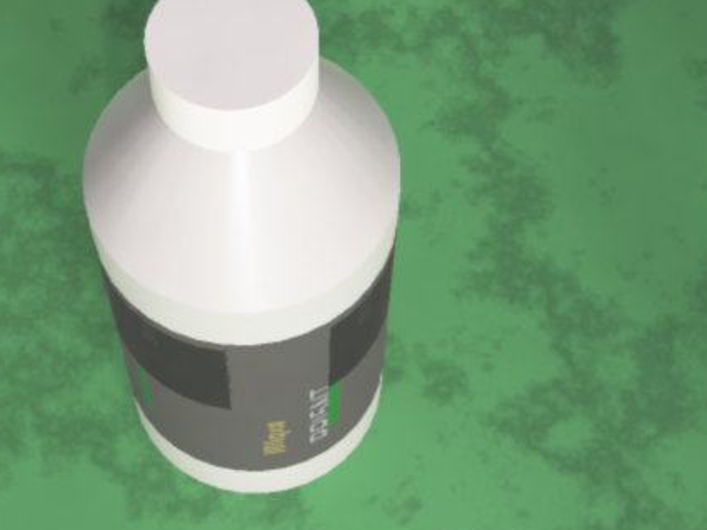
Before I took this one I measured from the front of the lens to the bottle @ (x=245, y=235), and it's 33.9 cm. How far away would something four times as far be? 135.6 cm
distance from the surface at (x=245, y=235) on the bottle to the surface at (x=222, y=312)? about 2 cm
